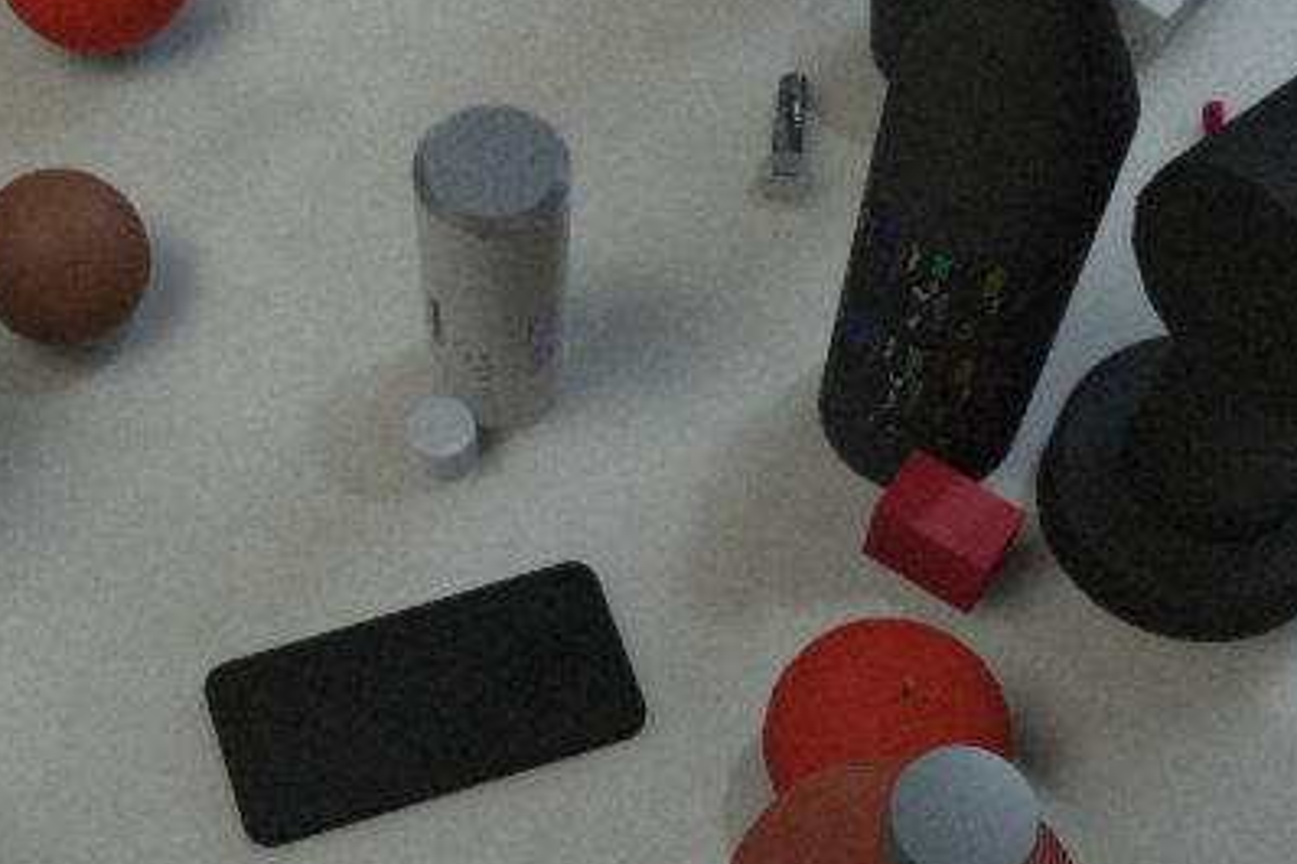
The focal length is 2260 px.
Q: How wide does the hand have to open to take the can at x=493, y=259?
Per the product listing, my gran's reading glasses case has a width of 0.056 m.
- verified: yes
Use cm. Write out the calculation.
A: Distance from the camera ~ 77.1 cm
Endpoints: (422, 265), (568, 265)
Size in pixels = 568 - 422 = 146 px
True size = distance from the camera * size in pixels / focal length = 77.1 * 146 / 2260 = 5.0 cm
